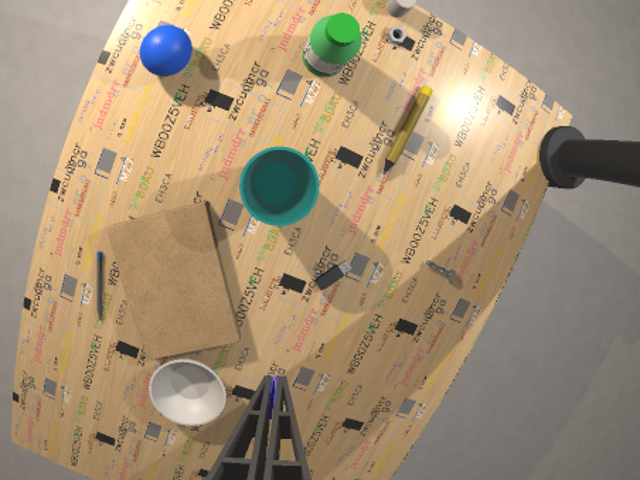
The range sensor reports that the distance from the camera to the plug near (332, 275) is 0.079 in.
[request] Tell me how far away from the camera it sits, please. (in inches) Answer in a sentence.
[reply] That 0.079 in doesn't fit this picture. I'd estimate 18.4 in.
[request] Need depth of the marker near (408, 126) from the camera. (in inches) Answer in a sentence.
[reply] The marker near (408, 126) sits about 17.5 in away.
